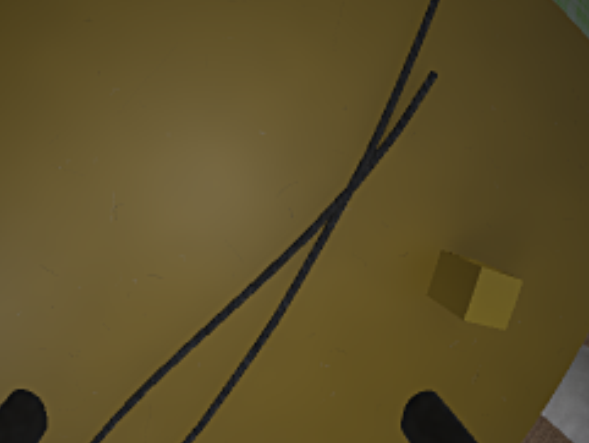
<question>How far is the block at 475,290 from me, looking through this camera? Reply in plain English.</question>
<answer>The depth of the block at 475,290 is 15.9 centimeters.</answer>
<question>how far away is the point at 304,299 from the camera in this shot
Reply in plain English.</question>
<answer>Measured from the camera, the point at 304,299 is 18 centimeters away.</answer>
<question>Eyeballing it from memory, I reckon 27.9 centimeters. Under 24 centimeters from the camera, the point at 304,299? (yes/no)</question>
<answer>Yes.</answer>
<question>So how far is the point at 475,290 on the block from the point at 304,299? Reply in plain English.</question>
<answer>Straight-line distance, the point at 475,290 on the block to the point at 304,299: 7.5 centimeters.</answer>
